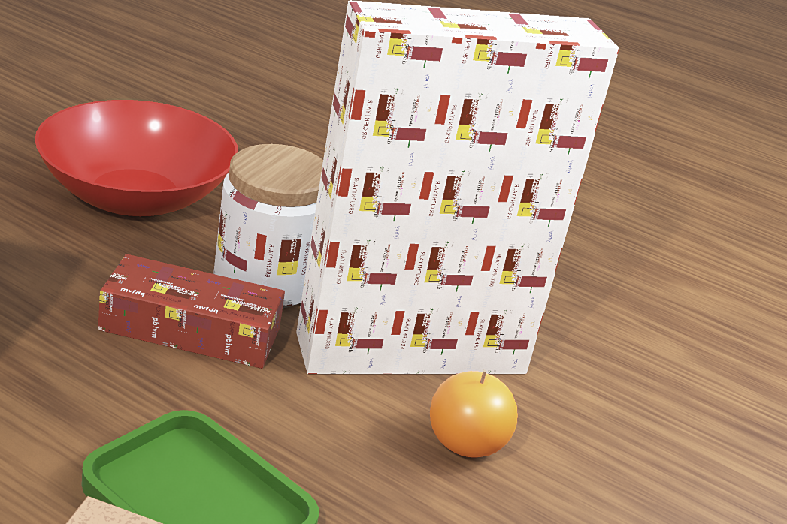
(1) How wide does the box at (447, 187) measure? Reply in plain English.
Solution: For the box at (447, 187), the width is 18.5 cm.
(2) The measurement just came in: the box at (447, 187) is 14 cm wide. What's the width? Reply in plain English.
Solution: In reality, the box at (447, 187) is 14 cm wide.
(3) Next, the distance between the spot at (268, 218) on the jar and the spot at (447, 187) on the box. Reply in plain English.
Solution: The segment joining the spot at (268, 218) on the jar and the spot at (447, 187) on the box has a length of 11.8 cm.
